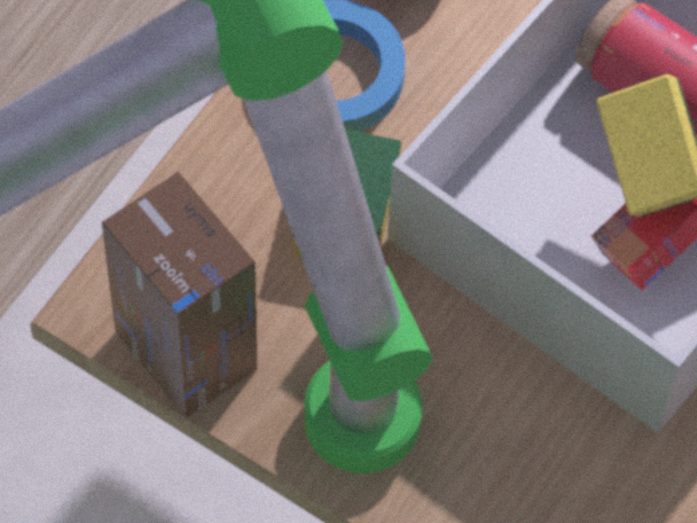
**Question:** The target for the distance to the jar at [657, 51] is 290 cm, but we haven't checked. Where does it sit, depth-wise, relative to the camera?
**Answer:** The depth is 212 cm.

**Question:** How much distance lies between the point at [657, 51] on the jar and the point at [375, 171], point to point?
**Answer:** Close to 24 cm.

